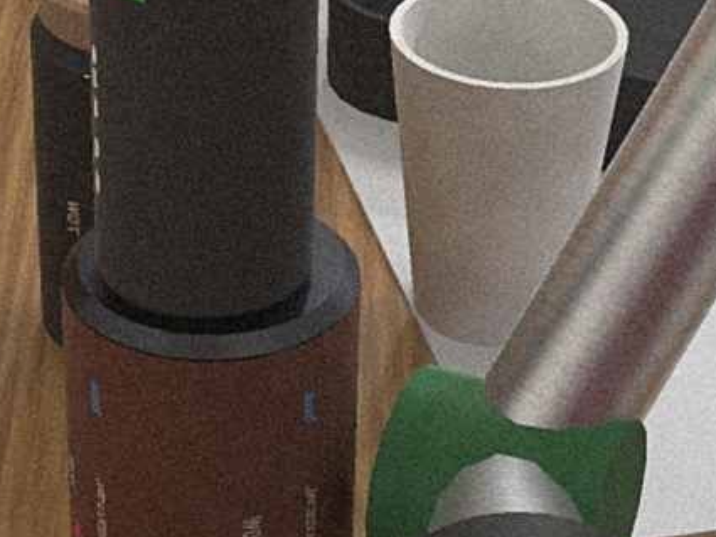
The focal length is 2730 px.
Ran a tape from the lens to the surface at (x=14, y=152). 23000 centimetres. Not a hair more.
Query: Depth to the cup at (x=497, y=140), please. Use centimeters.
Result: 79 centimetres
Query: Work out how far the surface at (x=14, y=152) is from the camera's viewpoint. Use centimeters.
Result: I think there's been a mix-up: it looks like 93 centimetres, not 23000 centimetres.
